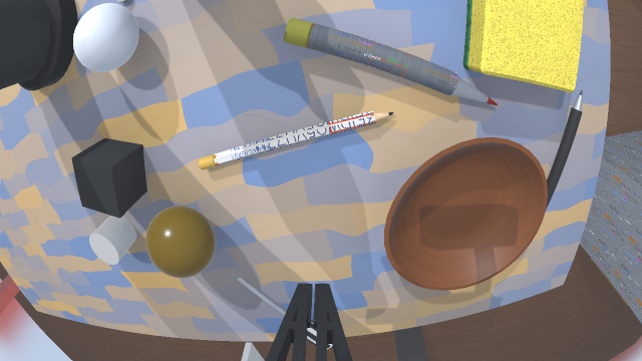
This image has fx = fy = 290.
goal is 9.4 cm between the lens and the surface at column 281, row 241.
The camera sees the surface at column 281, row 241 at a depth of 21.4 cm.
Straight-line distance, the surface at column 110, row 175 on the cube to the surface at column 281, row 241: 12.8 cm.
